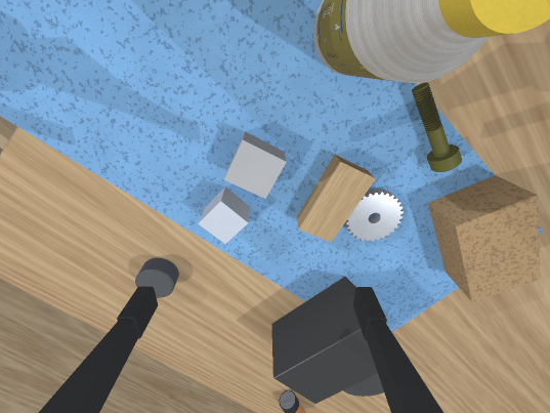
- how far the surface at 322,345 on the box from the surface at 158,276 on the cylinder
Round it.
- 0.17 m
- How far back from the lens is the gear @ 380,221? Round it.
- 0.26 m
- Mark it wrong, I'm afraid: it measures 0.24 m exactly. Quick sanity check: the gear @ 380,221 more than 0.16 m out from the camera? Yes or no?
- yes
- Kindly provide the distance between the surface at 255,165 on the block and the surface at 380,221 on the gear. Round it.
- 0.12 m
